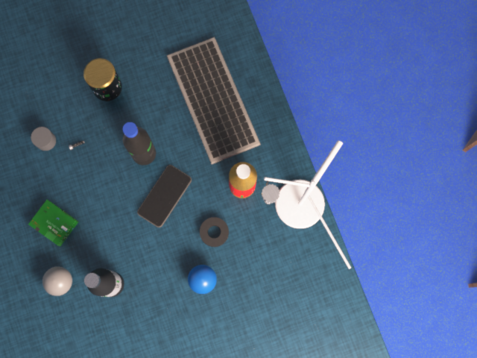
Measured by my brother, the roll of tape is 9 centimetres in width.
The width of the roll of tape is 9 centimetres.
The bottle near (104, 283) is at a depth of 190 centimetres.
